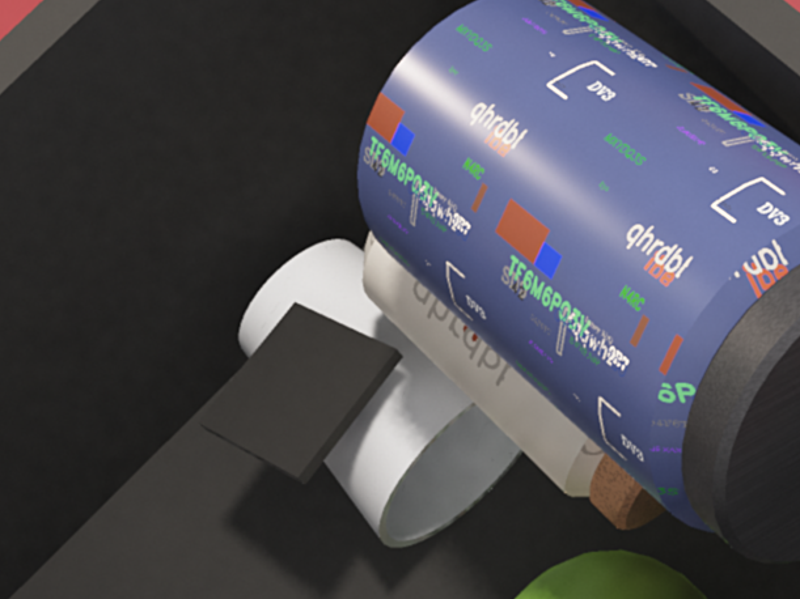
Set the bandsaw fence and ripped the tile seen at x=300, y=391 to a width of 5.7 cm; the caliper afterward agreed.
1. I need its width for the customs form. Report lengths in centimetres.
5.7 cm
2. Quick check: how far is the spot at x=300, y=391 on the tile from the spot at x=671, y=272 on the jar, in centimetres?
25.7 cm
